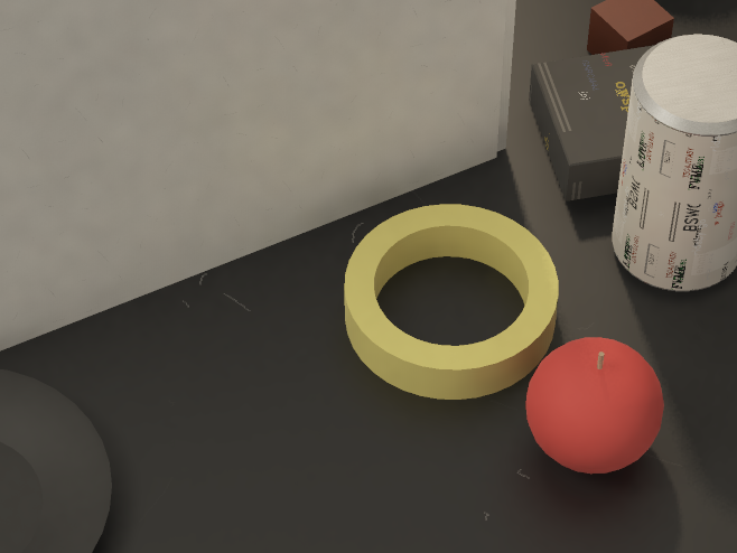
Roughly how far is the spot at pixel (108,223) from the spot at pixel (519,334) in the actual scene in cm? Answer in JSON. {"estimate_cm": 20.4}
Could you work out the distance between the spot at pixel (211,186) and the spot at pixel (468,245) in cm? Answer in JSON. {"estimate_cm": 13.7}
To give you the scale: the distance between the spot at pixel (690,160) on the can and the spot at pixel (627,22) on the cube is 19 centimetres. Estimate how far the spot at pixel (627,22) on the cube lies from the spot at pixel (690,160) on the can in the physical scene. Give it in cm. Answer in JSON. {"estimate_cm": 19}
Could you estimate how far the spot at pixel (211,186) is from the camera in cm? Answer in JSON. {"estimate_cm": 111.6}
